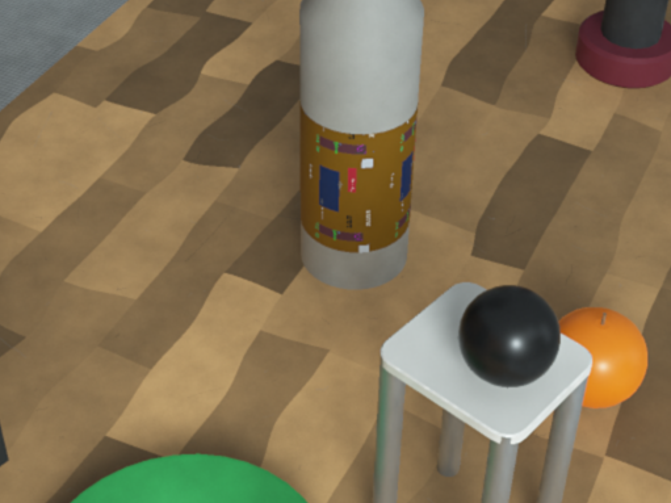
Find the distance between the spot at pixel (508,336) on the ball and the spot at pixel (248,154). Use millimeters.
519 mm
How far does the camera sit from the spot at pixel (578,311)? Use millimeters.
911 mm
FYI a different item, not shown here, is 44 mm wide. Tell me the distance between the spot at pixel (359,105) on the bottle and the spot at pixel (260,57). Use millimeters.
389 mm
